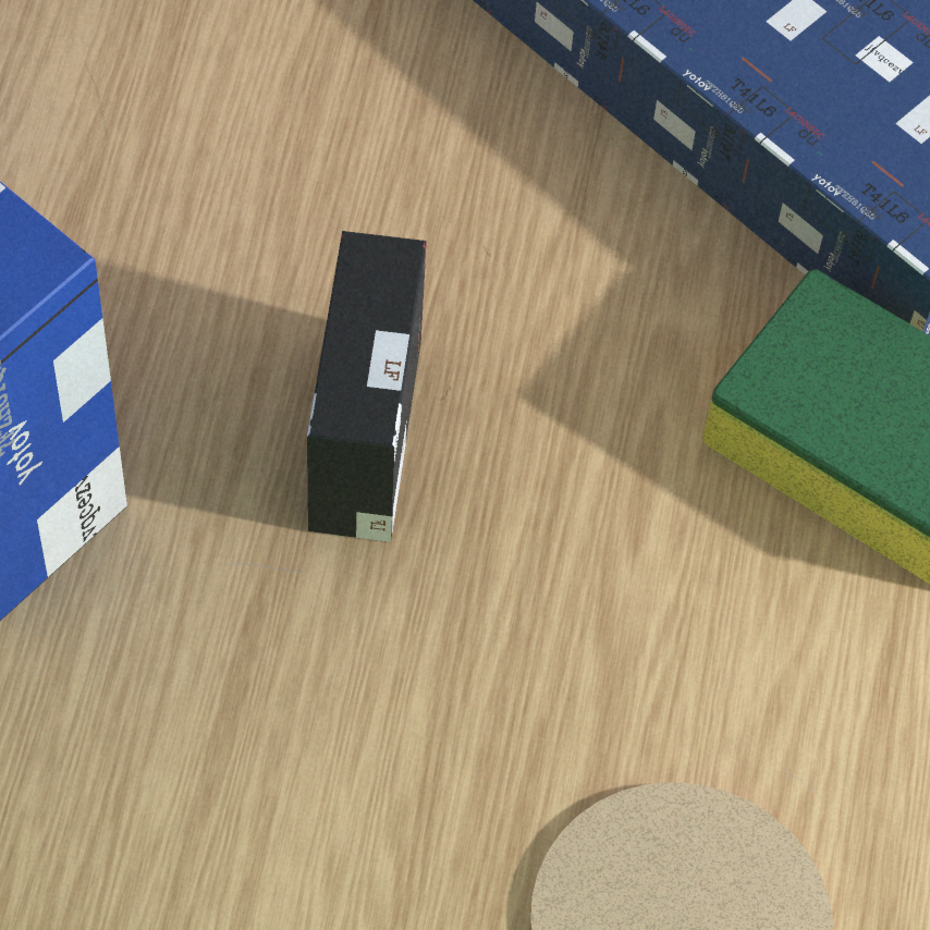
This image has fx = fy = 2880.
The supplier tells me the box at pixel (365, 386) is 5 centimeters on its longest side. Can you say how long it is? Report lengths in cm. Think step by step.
True span = 5.0 cm (your figure)
So the length is 5.0 cm.
